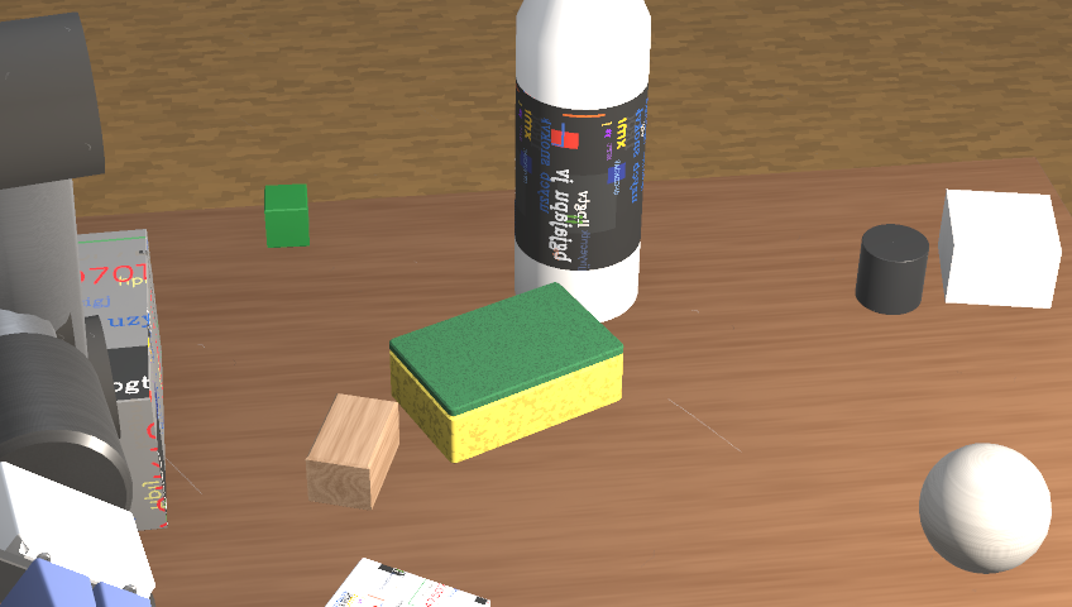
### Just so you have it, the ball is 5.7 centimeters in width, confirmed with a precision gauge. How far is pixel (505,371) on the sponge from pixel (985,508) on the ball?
About 23.8 centimeters.

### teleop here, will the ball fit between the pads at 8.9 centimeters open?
Yep.

